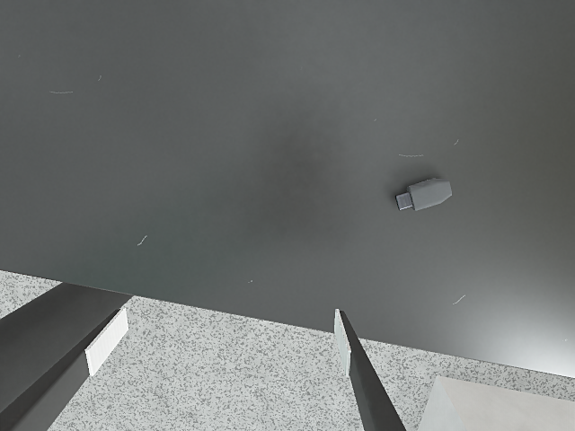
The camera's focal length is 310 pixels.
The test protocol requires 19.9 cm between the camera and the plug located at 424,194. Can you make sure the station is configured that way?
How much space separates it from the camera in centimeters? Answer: Looks like 15.6 cm.
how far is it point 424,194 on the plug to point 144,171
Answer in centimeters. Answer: That's roughly 14.6 cm.
